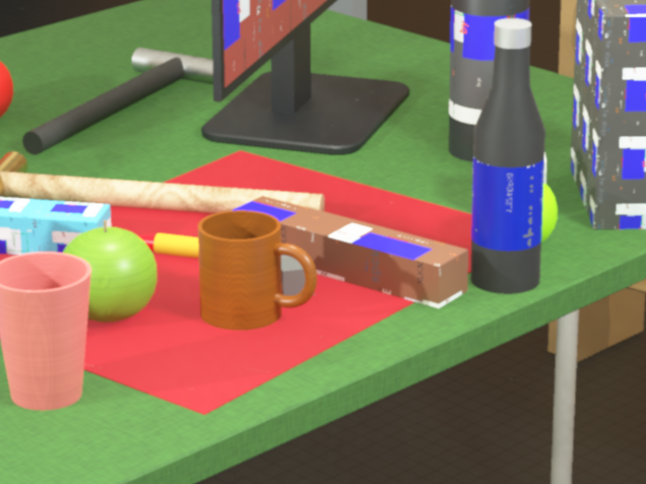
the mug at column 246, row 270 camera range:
184 centimetres
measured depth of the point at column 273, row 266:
186 centimetres
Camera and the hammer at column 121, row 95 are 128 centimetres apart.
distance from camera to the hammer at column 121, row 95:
128 centimetres
